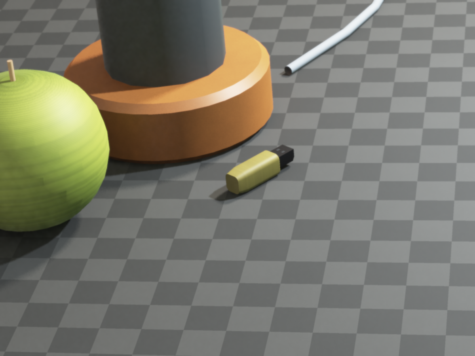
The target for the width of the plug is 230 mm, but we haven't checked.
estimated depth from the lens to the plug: 769 mm
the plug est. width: 13 mm
